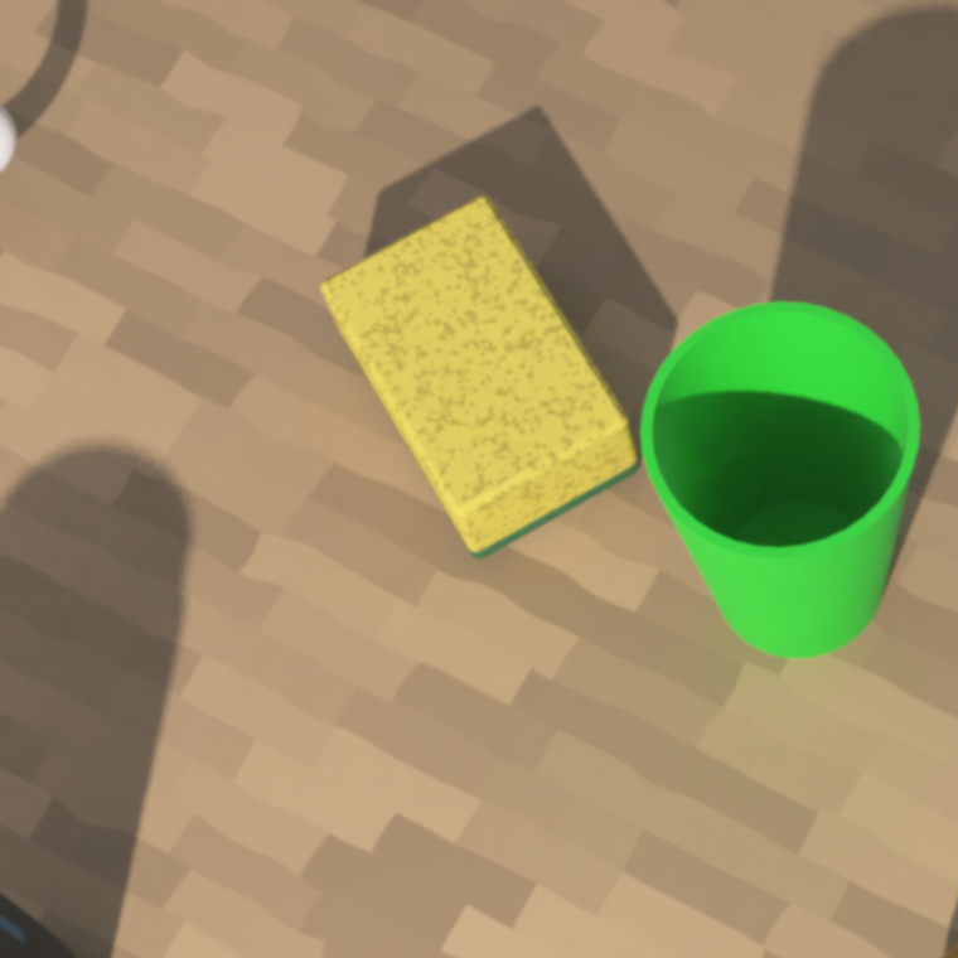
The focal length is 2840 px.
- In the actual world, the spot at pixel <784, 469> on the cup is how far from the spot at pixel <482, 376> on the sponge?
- roughly 9.5 cm
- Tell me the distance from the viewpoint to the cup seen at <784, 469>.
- roughly 84.9 cm
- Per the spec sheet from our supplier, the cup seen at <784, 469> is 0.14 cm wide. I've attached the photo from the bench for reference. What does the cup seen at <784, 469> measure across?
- About 7.2 cm, going by the photo. Is 0.14 cm a typo?
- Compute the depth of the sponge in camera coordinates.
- roughly 85 cm
